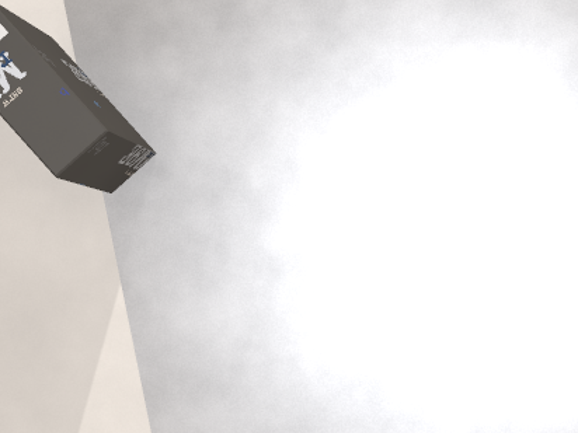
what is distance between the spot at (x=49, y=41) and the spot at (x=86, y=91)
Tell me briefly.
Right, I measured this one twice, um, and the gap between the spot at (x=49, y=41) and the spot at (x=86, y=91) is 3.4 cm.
The Euclidean distance from the spot at (x=49, y=41) to the spot at (x=86, y=91) measures 3.4 cm.
